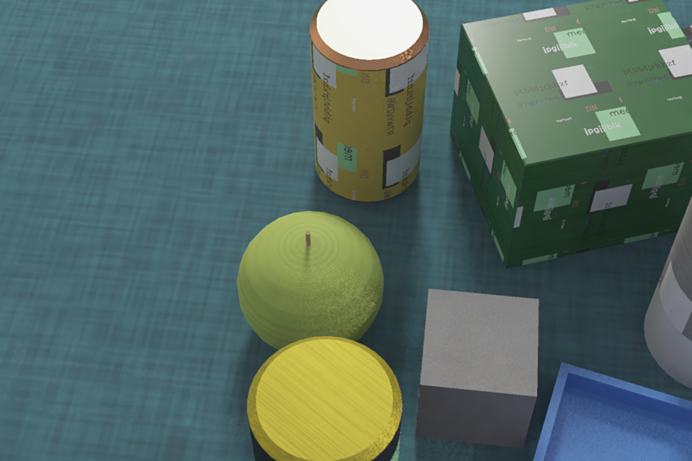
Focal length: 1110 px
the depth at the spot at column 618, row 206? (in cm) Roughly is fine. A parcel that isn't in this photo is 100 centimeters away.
63 centimeters

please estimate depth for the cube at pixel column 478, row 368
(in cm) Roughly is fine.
55 centimeters

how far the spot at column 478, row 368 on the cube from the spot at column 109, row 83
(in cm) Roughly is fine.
35 centimeters

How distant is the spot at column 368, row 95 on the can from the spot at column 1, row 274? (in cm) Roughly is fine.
24 centimeters

